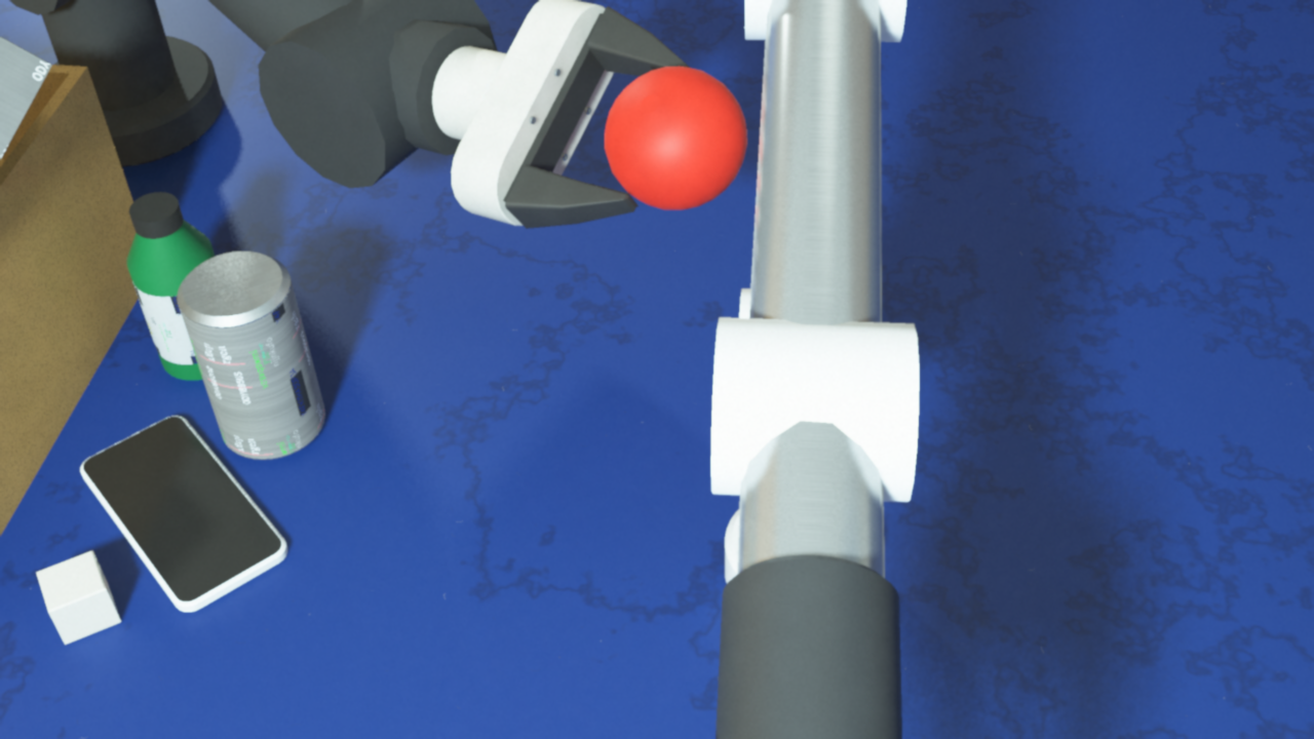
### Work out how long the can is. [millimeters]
The true length of the can, not its pixel size, is 131 mm.

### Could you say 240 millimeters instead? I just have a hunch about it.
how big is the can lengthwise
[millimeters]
The true length of the can, not its pixel size, is 131 mm.

